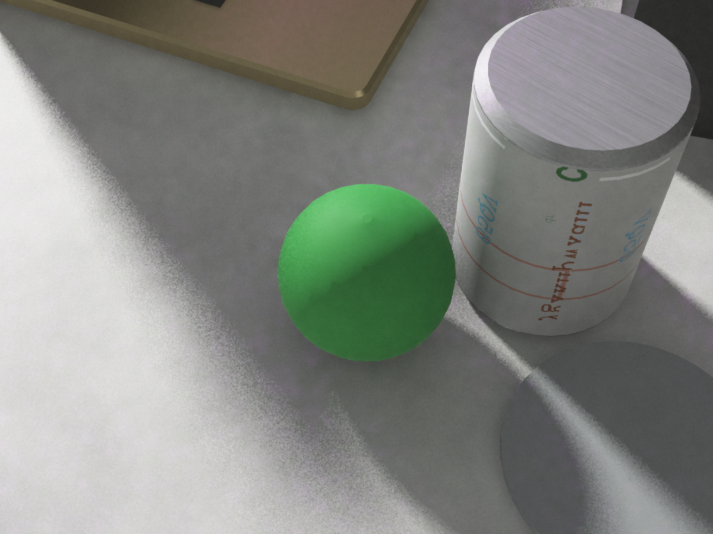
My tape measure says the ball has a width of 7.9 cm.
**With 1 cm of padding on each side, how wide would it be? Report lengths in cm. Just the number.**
9.9

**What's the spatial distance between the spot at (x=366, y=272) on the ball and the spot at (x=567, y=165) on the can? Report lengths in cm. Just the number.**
9.5

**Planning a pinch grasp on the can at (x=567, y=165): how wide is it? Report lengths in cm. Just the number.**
8.9

